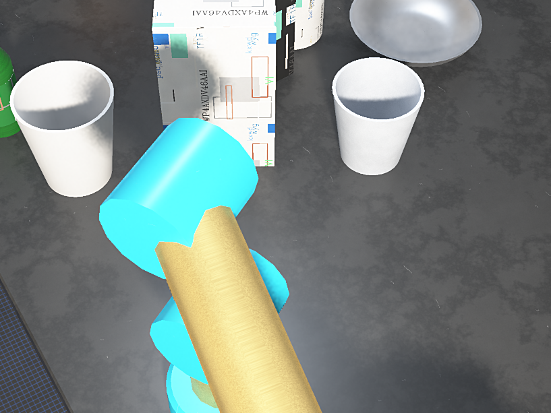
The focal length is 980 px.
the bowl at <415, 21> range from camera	106.8cm
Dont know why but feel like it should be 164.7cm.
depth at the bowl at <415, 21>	106.8cm
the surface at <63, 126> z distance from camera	92.5cm
